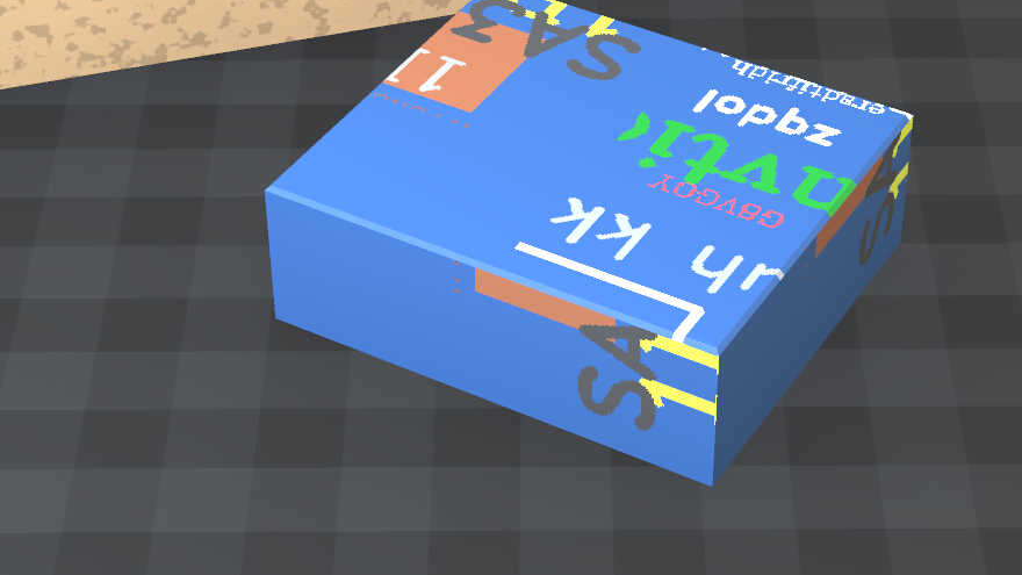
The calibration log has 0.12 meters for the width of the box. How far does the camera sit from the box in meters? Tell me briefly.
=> The box sits 0.58 meters from the camera.
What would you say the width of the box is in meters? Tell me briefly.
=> The box measures 0.12 meters across.
